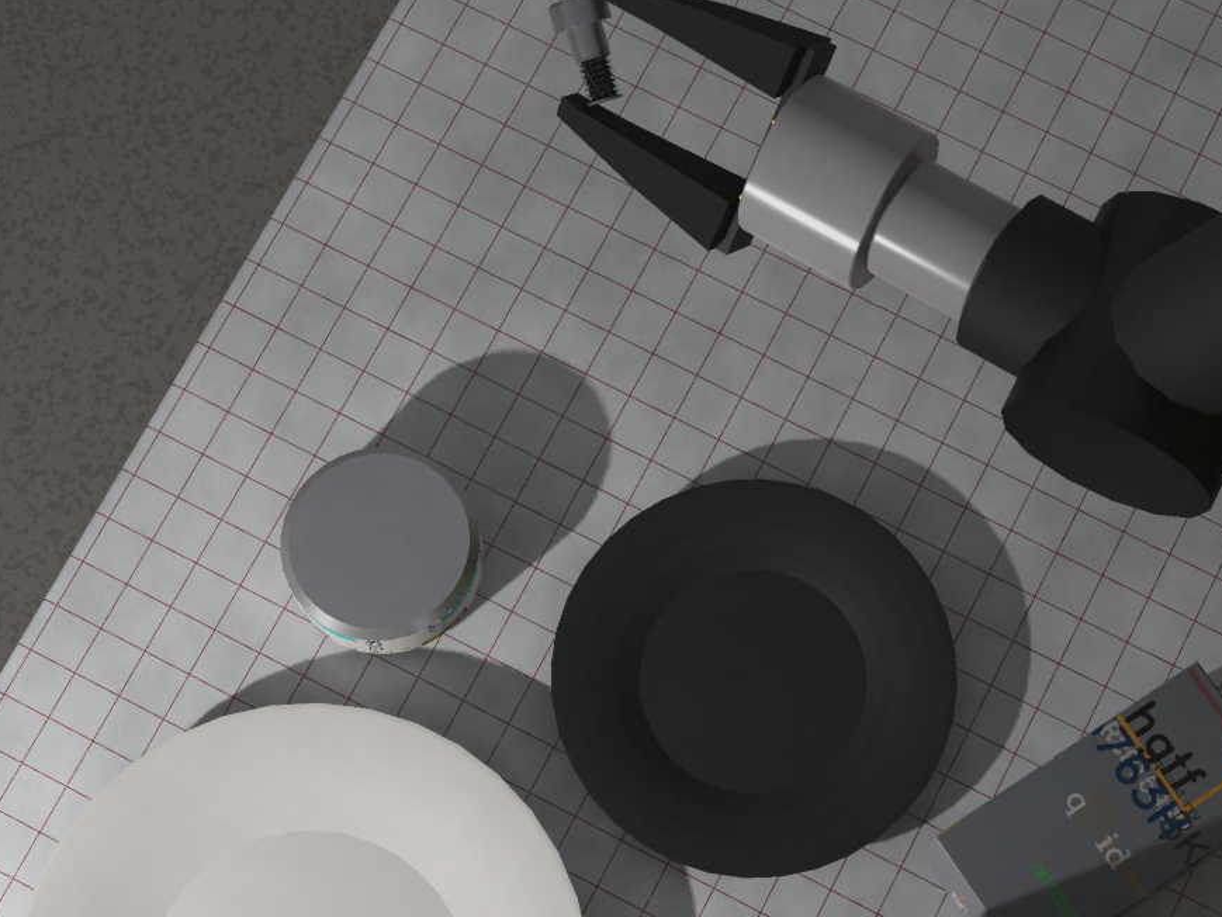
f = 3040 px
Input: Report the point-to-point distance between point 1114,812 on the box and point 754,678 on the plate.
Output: About 17cm.
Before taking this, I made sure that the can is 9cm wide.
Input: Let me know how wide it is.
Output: 9cm.
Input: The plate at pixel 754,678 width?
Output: About 18cm.
